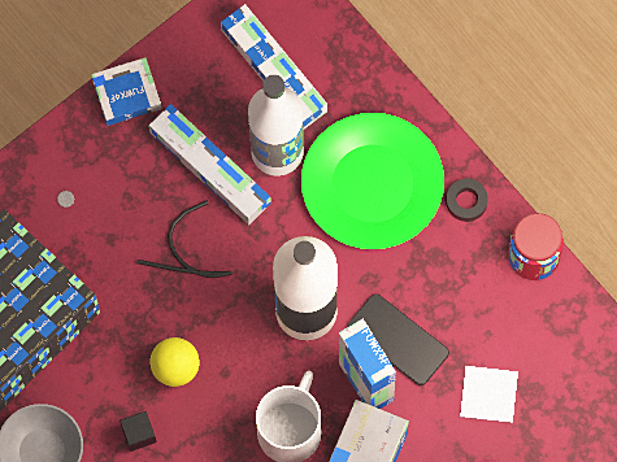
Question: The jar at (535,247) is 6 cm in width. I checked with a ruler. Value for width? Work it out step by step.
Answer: Actual size = 6.0 cm (your figure)
There's nothing to calculate: the width is 6.0 cm.
